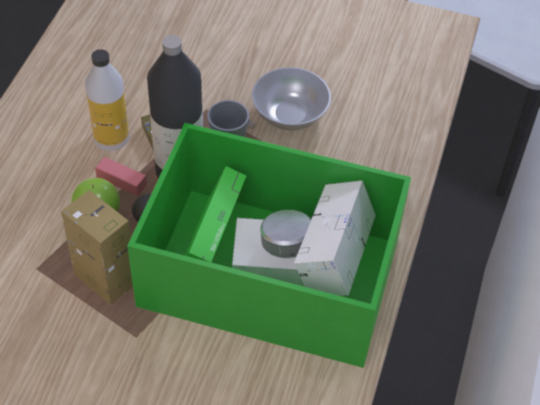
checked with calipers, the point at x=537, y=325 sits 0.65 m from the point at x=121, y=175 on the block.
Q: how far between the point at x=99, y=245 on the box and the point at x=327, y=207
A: 0.28 m
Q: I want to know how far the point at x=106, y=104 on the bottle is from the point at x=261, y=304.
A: 0.36 m
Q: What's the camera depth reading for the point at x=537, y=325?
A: 0.94 m
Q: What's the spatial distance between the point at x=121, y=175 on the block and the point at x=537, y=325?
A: 0.65 m
